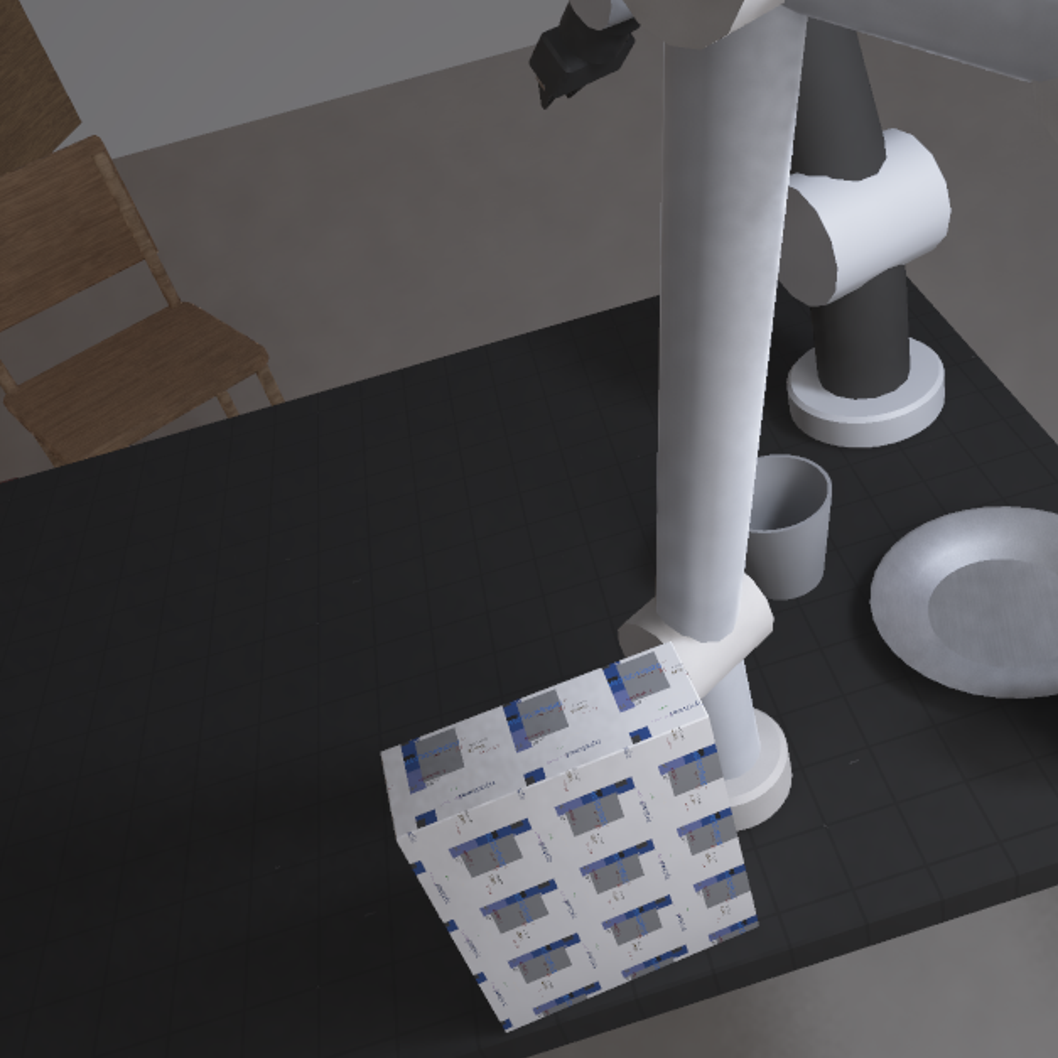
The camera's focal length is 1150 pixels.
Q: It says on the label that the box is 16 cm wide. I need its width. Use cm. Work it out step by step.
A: True span ≈ 16.0 cm (from the question)
So the width is 16.0 cm.
